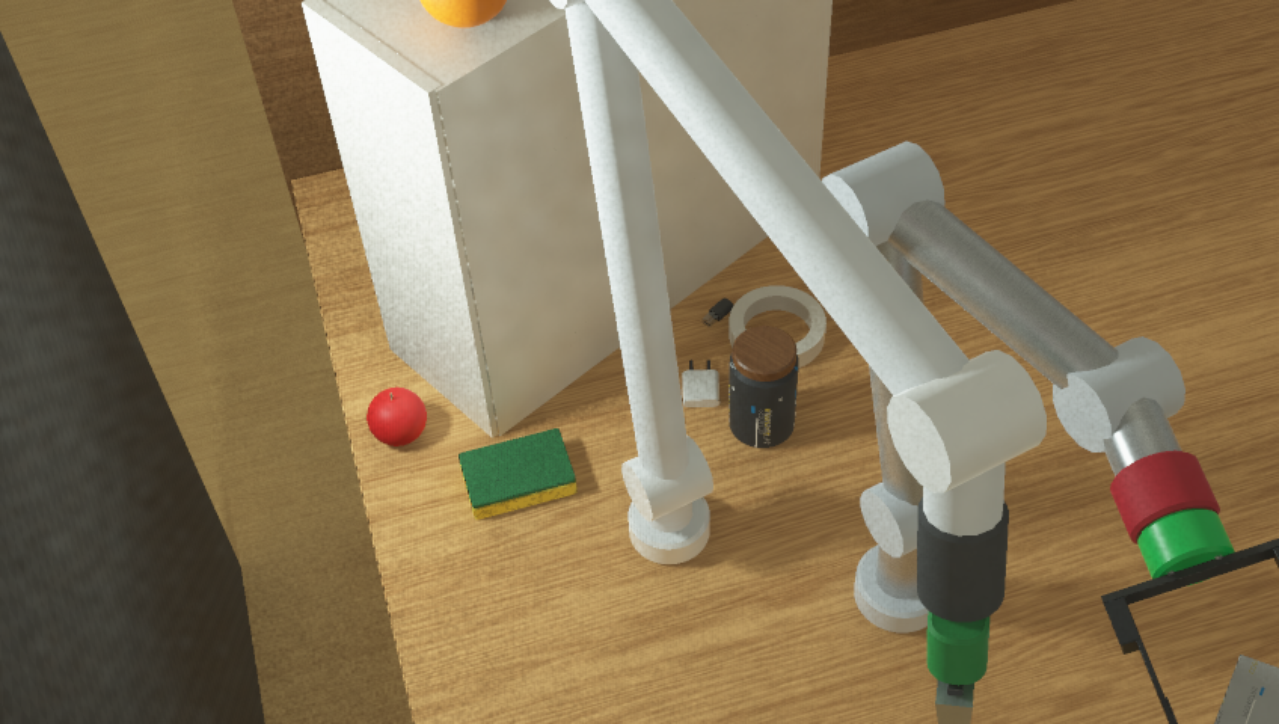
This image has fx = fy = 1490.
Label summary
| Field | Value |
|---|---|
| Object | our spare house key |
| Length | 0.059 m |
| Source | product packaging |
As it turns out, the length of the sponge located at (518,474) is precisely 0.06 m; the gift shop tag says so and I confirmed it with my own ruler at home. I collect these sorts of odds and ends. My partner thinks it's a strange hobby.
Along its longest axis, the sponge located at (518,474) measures 0.06 m.
